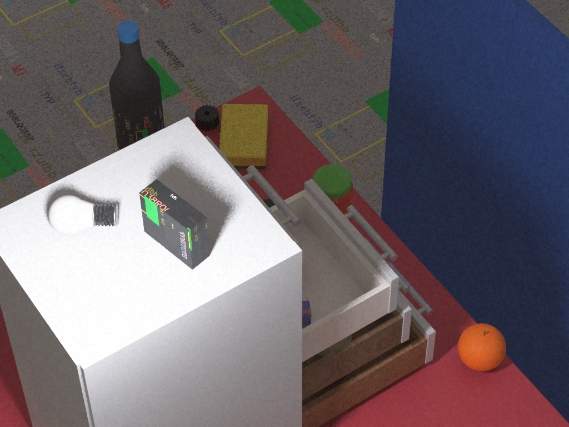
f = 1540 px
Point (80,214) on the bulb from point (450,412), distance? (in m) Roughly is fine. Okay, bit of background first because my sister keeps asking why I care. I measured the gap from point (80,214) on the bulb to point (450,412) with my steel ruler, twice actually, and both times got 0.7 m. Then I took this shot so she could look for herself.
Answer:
0.7
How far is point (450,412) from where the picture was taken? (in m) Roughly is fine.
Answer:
2.2
